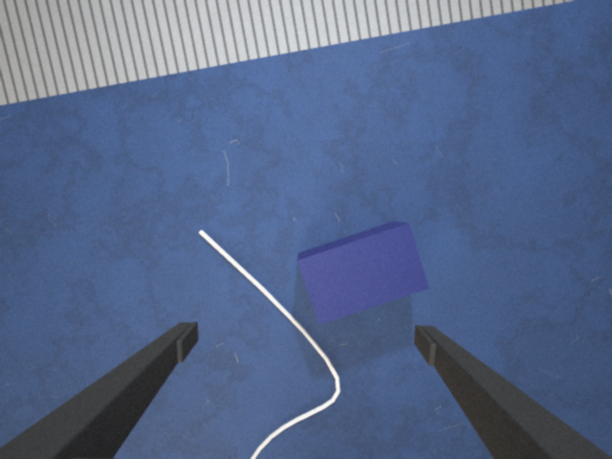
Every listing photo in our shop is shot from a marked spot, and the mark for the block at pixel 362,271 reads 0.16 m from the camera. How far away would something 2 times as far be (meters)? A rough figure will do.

0.32

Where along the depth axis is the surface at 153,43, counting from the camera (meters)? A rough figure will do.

0.8

